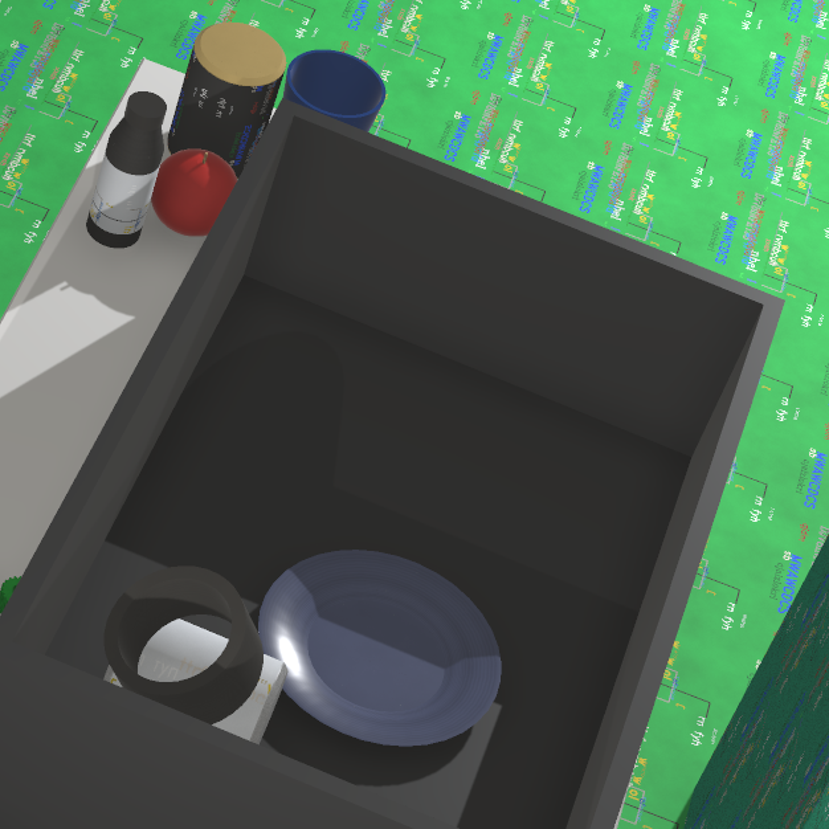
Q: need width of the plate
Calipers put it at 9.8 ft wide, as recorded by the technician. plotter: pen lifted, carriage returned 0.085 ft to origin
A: 9.8 ft can't be right. It looks like about 0.6 ft.
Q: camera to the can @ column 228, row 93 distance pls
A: Maybe 8.5 ft.
